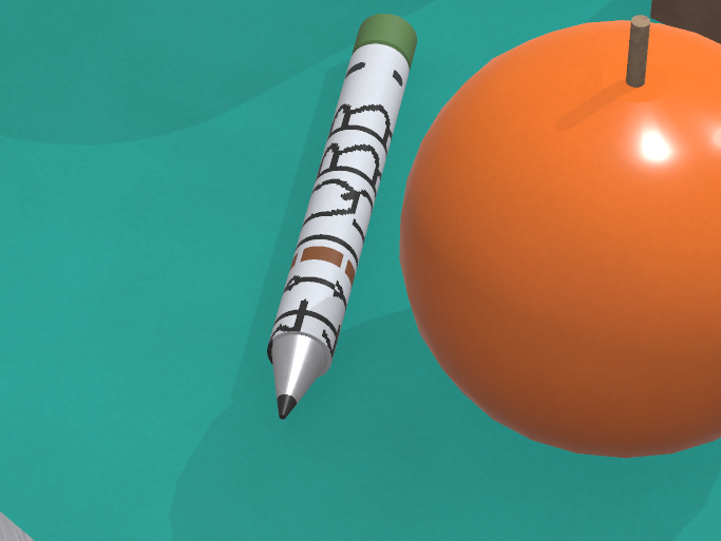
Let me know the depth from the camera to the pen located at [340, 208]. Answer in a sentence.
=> The distance between the lens and the pen located at [340, 208] is 0.514 meters.
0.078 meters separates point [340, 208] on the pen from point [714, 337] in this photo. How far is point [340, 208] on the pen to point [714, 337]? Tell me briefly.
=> Straight-line distance, point [340, 208] on the pen to point [714, 337]: 0.078 meters.
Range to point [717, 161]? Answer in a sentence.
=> Point [717, 161] sits 0.463 meters from the camera.
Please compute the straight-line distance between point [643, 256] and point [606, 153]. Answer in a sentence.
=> The vector from point [643, 256] to point [606, 153] has a length of 0.015 meters.
